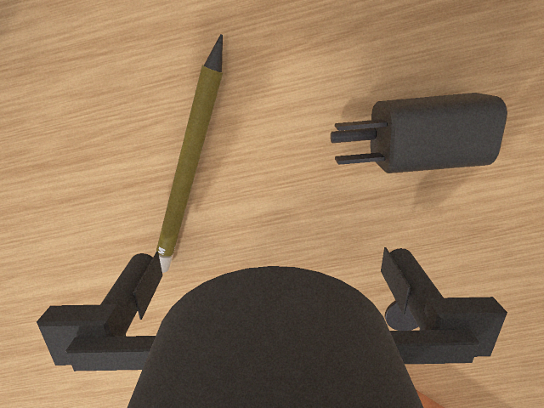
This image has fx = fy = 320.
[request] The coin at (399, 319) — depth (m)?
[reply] 0.177 m
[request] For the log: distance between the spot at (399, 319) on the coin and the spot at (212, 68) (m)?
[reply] 0.158 m
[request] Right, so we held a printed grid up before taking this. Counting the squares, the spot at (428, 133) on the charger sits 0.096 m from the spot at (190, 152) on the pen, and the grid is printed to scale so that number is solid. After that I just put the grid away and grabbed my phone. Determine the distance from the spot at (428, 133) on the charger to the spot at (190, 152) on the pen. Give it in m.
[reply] 0.096 m
